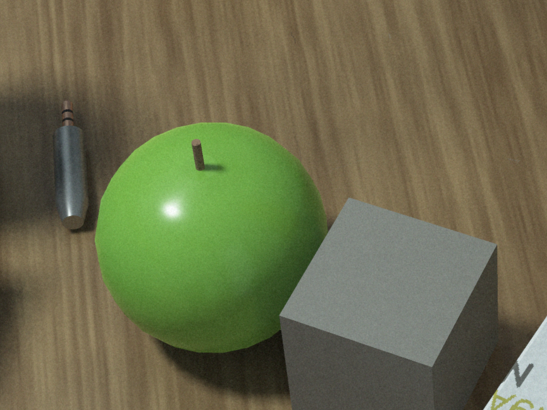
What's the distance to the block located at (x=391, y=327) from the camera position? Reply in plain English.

I'd estimate 57.9 centimetres.

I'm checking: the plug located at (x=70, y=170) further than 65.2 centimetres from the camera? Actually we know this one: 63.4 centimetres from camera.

No

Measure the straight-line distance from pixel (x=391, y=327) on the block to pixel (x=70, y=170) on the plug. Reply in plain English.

I get 12.8 centimetres.

